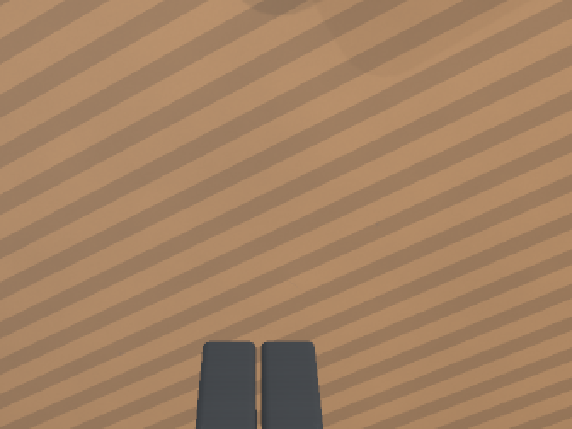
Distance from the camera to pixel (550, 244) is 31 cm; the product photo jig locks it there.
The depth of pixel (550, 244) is 31 cm.
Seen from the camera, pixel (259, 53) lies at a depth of 26.9 cm.
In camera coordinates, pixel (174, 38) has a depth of 26.5 cm.
